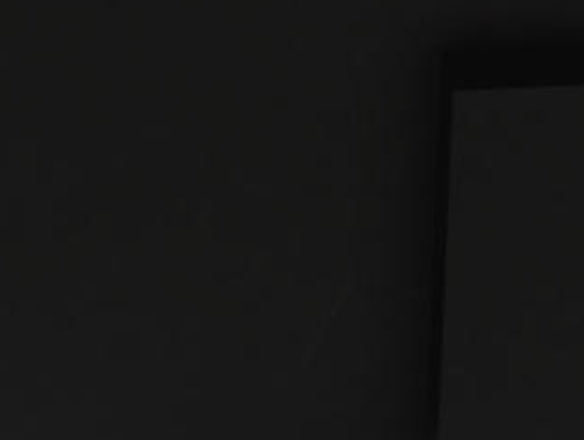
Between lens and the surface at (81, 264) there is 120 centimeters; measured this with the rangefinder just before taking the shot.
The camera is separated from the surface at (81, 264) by 120 centimeters.
